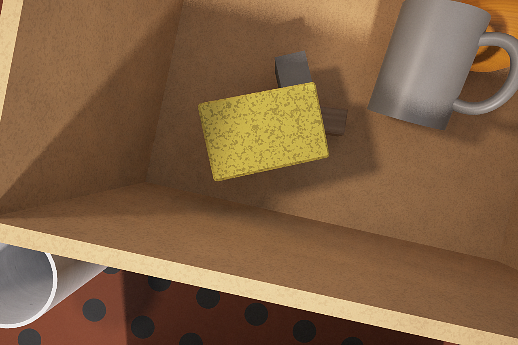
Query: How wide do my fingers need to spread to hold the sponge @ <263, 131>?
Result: Approx. 0.061 metres.
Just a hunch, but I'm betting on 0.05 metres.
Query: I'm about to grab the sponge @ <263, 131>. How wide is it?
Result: Approx. 0.061 metres.
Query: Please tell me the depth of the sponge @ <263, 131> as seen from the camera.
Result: Approx. 0.272 metres.
